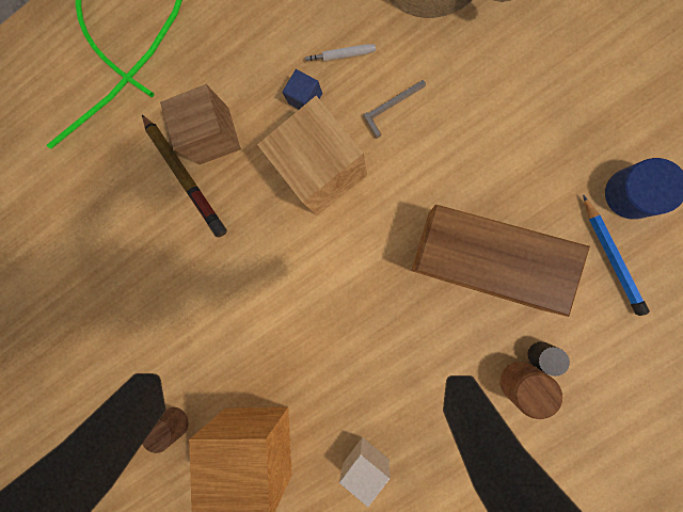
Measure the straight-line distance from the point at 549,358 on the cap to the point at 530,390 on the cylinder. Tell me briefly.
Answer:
Approximately 1 inch.
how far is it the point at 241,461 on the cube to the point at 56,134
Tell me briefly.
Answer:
Roughly 11.8 inches in a straight line.
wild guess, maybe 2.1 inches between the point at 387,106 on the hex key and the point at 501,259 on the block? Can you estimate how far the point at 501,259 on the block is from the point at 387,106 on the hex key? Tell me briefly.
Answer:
Looks like 5.3 inches.
